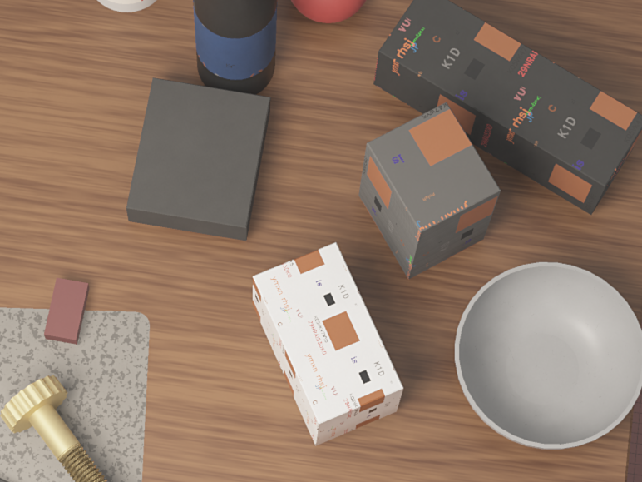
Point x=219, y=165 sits 1.52 metres from the camera.
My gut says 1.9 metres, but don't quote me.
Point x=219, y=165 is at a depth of 1.52 metres.
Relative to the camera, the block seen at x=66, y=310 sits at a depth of 1.5 metres.
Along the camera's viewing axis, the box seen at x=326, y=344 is 1.43 metres out.
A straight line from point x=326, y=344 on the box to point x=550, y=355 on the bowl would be 0.18 metres long.
